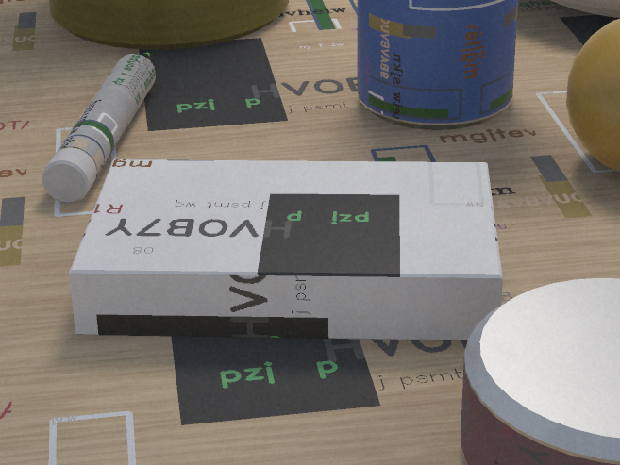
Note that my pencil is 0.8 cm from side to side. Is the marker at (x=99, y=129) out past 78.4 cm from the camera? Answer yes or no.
No.
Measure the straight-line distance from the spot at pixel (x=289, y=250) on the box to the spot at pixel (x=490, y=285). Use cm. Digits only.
6.4
